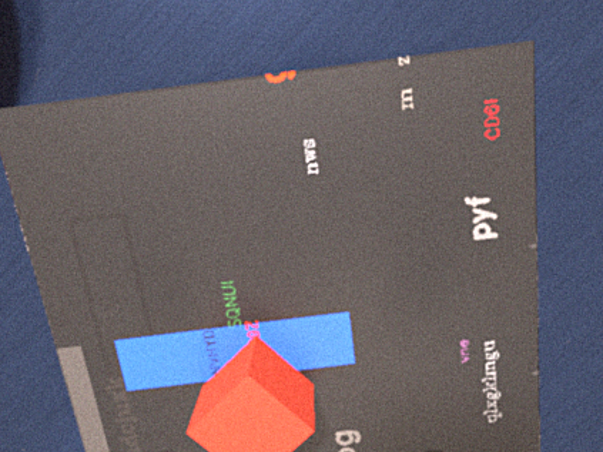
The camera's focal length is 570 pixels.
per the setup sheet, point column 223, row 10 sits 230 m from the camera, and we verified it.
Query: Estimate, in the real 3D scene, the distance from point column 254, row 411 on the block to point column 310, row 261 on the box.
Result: Just about 47 millimeters.
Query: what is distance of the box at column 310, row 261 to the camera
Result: The camera is 176 millimeters from the box at column 310, row 261.
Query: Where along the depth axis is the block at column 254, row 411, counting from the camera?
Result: Maybe 161 millimeters.
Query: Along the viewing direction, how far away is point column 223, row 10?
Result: Roughly 234 millimeters. The 230 m figure must have the wrong number or unit.
